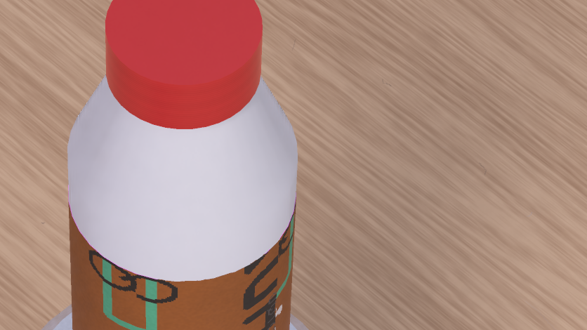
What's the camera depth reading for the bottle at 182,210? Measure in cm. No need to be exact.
66 centimetres
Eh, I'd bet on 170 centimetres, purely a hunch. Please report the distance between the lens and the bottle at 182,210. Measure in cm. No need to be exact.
66 centimetres
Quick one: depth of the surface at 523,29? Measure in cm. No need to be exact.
111 centimetres
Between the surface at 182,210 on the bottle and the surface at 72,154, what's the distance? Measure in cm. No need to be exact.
3 centimetres
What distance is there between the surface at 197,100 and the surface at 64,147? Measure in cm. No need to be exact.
43 centimetres
